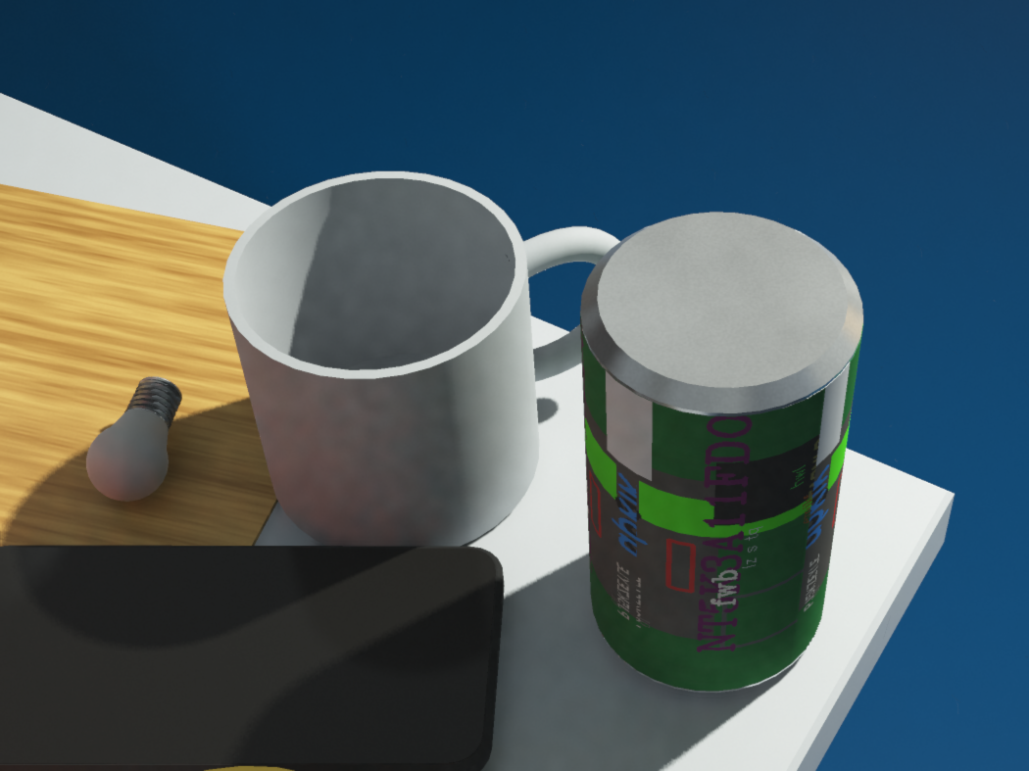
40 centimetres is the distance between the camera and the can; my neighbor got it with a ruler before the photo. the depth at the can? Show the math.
Distance from the camera ≈ 40.0 cm (as stated)
So the depth is 40.0 cm.
